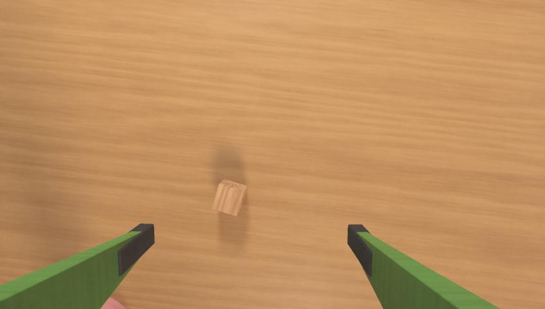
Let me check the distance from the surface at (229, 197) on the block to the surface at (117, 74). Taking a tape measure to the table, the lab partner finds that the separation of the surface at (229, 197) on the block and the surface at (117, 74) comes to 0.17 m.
0.17 m
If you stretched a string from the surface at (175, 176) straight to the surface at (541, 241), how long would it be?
0.392 m
